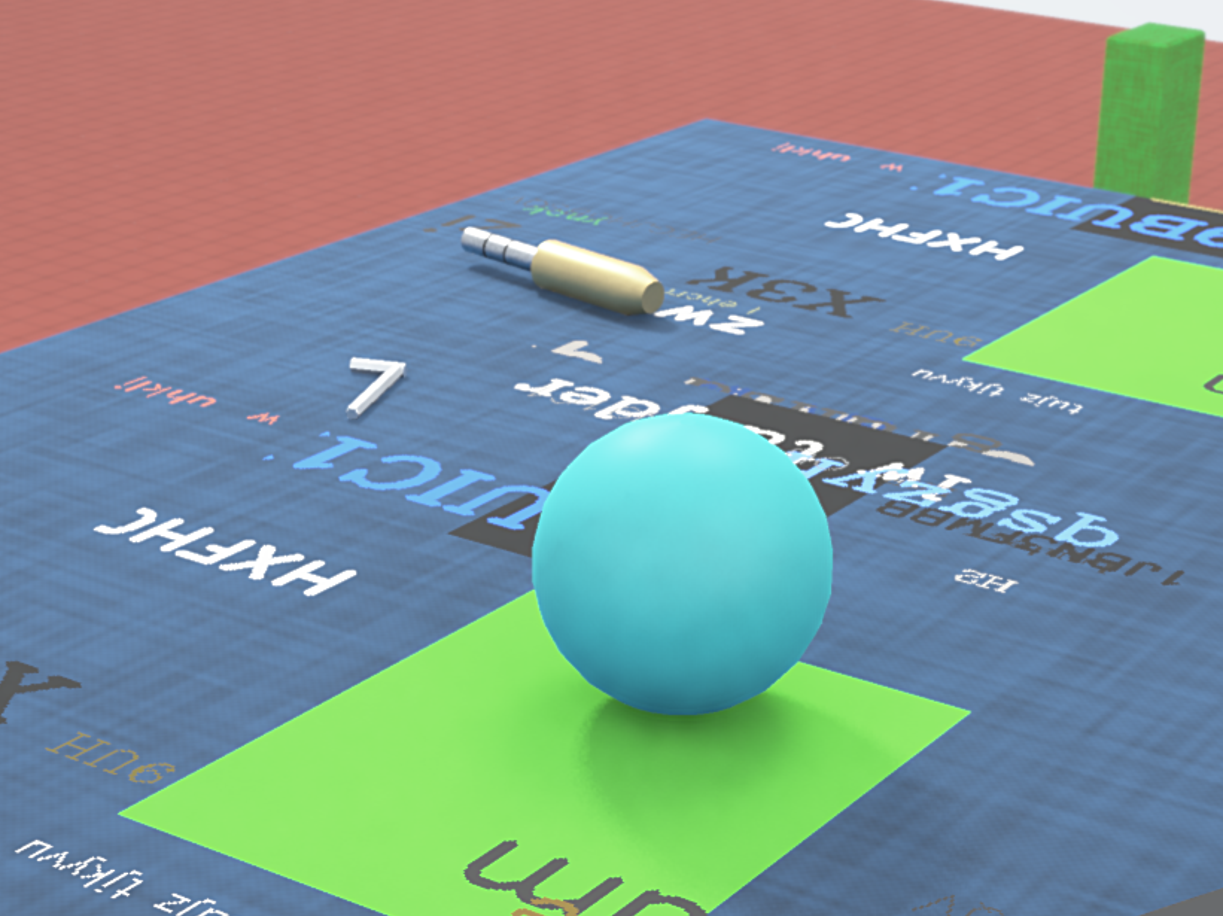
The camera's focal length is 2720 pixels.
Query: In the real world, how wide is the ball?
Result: Just about 4.9 cm.
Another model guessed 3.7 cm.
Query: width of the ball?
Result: It measures about 4.9 cm.
